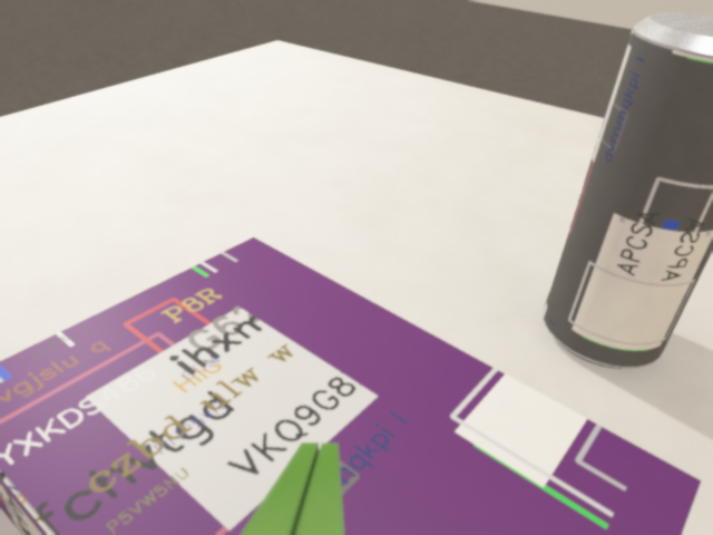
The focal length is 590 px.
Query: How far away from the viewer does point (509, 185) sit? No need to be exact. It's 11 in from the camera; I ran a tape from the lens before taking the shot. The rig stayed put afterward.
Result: 11 in
